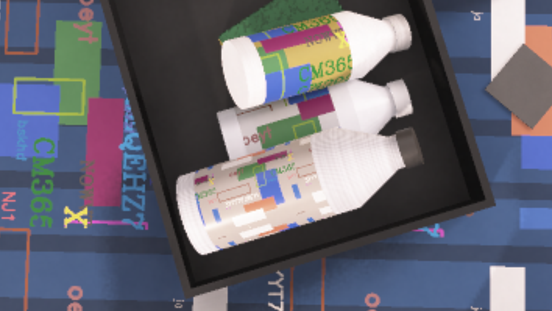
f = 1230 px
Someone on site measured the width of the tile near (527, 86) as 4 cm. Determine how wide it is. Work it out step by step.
Real size ≈ 4.0 cm (from the question)
So the width is 4.0 cm.
